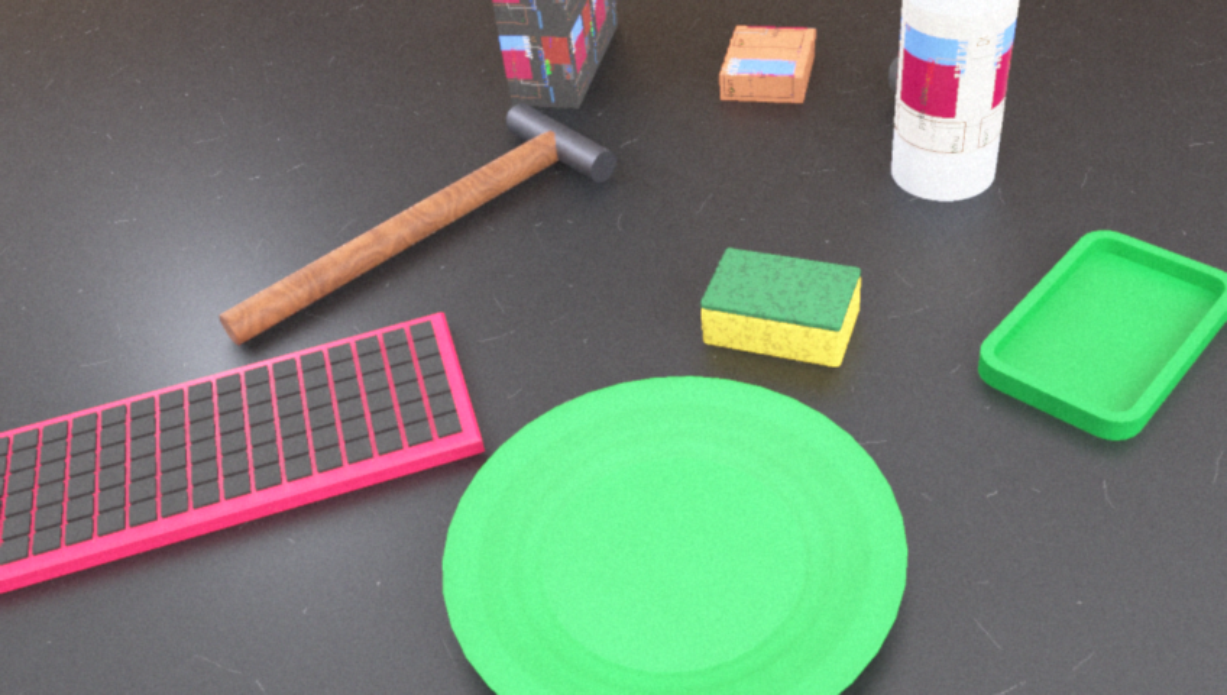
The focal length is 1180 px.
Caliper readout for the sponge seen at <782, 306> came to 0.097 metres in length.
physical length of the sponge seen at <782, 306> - 0.097 metres.
